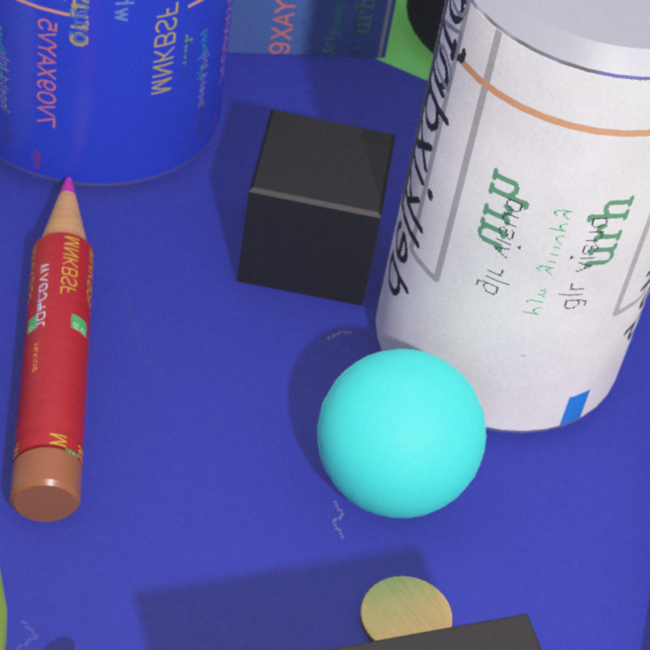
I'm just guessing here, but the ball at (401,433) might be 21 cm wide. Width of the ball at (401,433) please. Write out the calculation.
Depth ≈ 38.0 cm
Opposite edges: (317, 433), (485, 433)
Size in pixels = 485 - 317 = 168 px
Focal length ≈ 1650 px
Physical size = depth · size in pixels / focal length = 38.0 · 168 / 1650 = 3.9 cm
